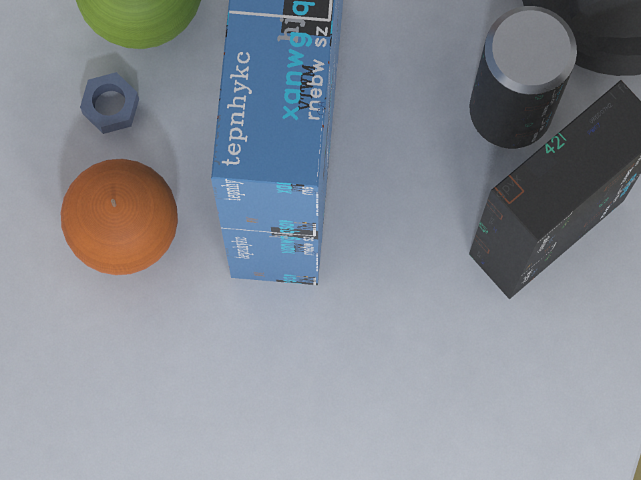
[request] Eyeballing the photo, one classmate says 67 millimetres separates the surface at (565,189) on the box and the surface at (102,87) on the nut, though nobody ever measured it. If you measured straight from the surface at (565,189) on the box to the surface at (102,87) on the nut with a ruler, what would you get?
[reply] 333 millimetres
